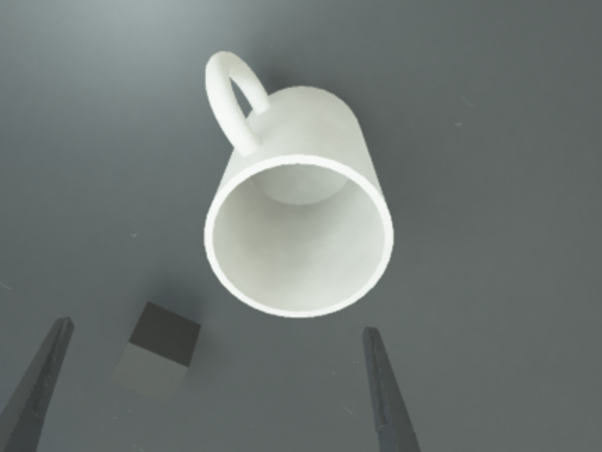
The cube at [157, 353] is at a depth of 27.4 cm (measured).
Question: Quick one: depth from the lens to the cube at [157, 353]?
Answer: 27.4 cm

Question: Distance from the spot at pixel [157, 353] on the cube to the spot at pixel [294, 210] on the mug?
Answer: 12.6 cm

